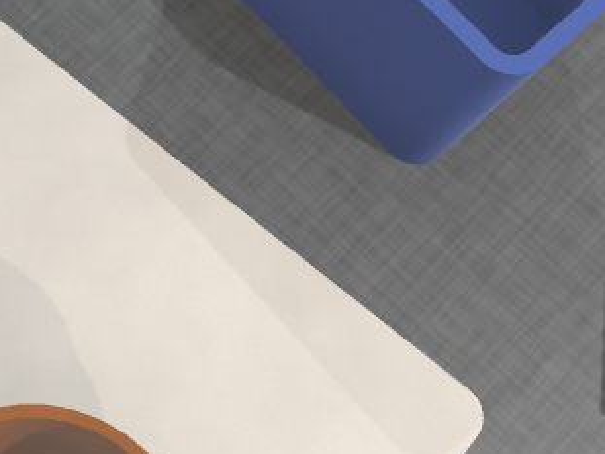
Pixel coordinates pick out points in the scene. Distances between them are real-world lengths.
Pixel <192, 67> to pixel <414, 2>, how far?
8.9 cm

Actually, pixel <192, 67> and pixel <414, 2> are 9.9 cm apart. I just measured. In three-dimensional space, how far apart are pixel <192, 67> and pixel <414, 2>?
9.9 cm

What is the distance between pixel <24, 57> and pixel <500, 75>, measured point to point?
16.7 cm

